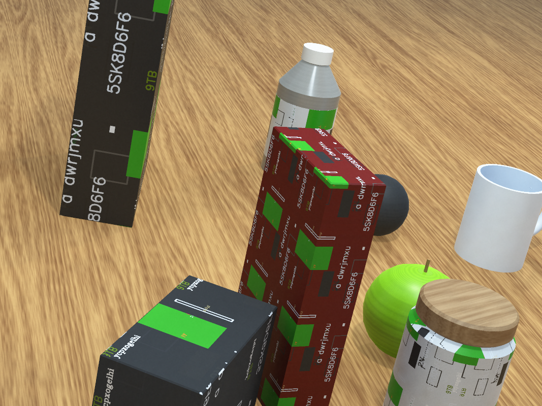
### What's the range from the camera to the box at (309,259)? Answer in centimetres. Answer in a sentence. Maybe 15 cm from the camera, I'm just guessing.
Relative to the camera, the box at (309,259) sits at a depth of 66.9 cm.

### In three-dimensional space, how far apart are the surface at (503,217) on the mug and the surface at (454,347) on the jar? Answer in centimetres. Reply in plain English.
Straight-line distance, the surface at (503,217) on the mug to the surface at (454,347) on the jar: 32.1 cm.

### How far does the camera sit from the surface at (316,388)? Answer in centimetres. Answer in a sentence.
Relative to the camera, the surface at (316,388) sits at a depth of 71.2 cm.

